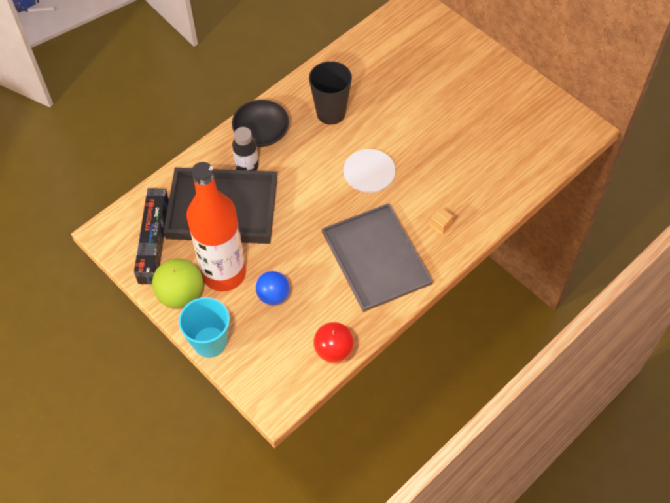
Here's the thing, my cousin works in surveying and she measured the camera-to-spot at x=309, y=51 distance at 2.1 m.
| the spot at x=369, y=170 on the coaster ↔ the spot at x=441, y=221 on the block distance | 0.13 m |
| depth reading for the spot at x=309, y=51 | 2.1 m |
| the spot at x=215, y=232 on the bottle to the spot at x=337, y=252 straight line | 0.2 m |
